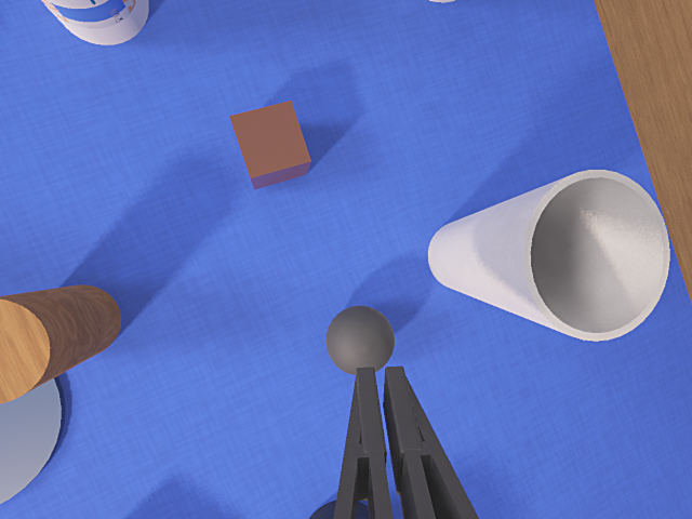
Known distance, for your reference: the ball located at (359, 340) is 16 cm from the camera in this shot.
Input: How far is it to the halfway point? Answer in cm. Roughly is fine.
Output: 8 cm
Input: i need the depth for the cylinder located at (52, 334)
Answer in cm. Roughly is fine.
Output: 12 cm
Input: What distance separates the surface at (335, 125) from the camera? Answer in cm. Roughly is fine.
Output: 19 cm
